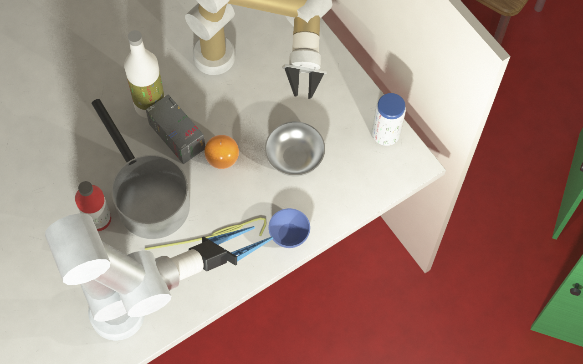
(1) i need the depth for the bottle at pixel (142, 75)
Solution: Somewhere near 2.36 metres.
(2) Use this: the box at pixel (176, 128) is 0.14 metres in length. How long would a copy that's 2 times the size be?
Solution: That comes to 0.28 metres.
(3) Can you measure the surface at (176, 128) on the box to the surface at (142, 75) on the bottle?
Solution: Straight line: 0.14 metres.
